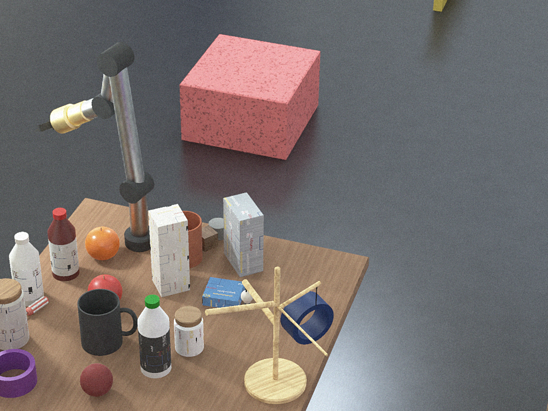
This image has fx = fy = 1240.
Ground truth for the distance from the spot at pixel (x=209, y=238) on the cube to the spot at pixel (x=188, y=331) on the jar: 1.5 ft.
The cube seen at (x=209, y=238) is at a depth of 11.5 ft.
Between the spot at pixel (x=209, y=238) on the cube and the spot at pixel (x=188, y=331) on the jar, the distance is 1.5 ft.
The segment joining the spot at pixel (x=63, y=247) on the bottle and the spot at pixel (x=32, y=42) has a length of 9.9 ft.
